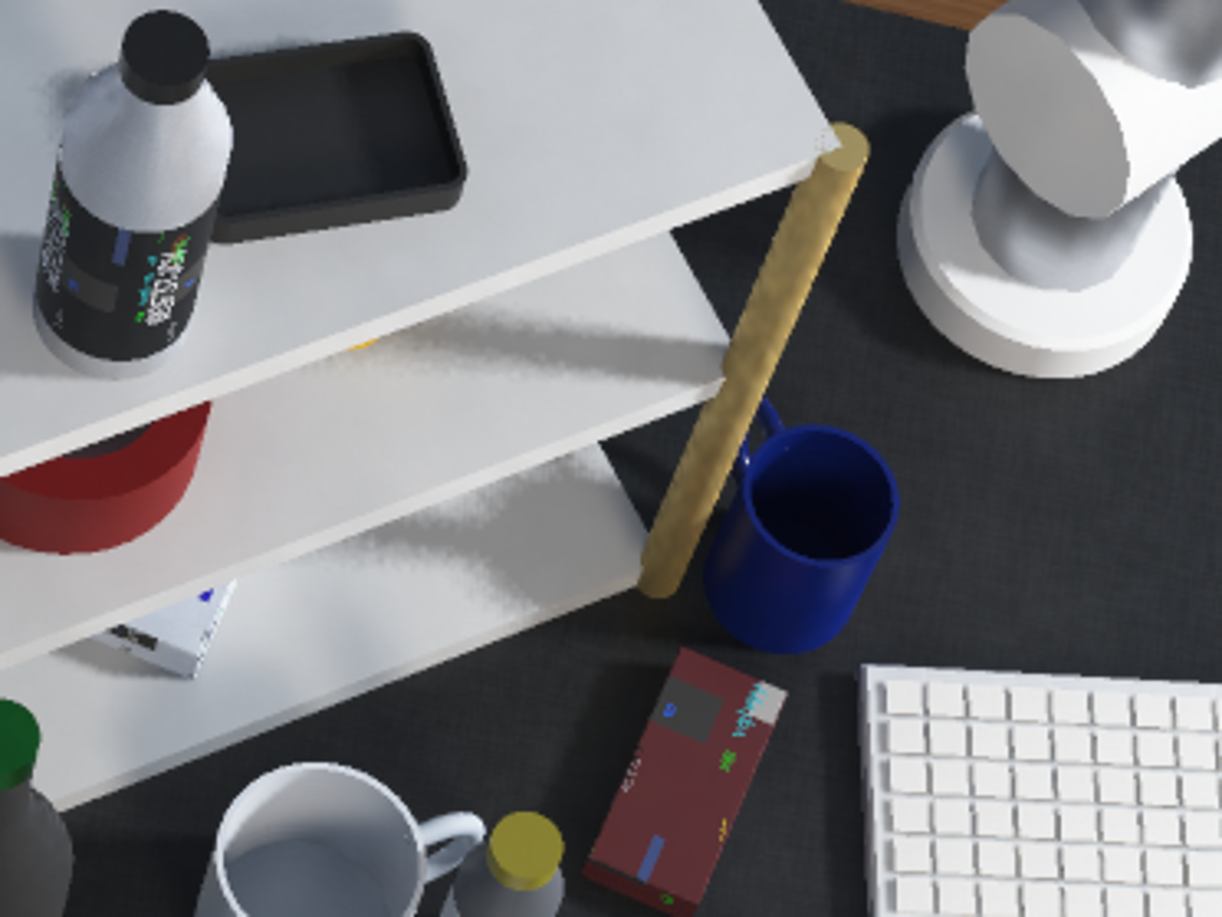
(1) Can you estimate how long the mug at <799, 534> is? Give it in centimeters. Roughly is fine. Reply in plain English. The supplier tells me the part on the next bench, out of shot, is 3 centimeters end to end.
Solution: Somewhere around 11 centimeters.
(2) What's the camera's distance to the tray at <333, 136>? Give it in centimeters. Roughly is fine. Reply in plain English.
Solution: The tray at <333, 136> sits about 206 centimeters away.
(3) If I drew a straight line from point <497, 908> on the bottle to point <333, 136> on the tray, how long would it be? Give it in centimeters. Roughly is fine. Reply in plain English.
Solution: Just about 36 centimeters.
